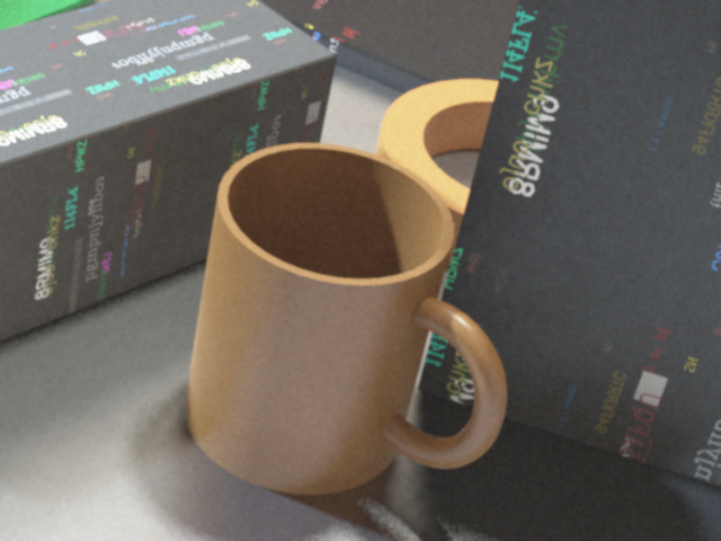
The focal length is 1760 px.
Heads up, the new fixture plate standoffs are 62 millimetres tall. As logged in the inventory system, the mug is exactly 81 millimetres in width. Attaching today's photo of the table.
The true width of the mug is 81 millimetres.
